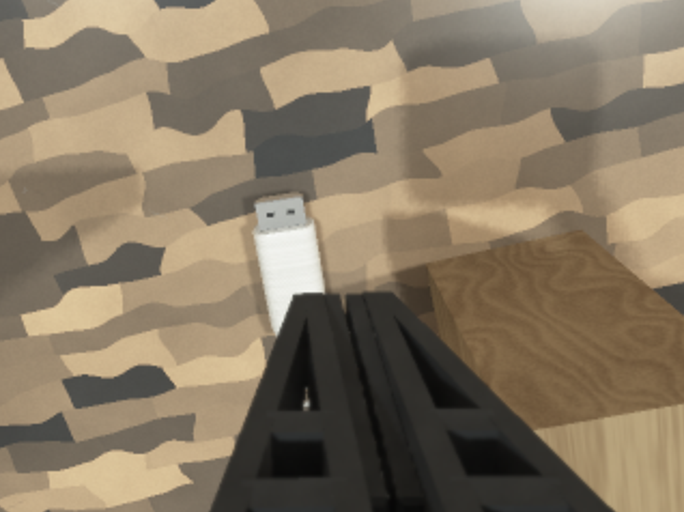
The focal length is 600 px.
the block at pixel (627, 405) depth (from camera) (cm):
13.3
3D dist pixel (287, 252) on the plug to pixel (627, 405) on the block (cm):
8.9
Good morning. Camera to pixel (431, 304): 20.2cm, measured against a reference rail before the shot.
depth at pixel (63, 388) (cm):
20.3
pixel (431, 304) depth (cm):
20.2
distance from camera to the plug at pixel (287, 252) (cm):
17.7
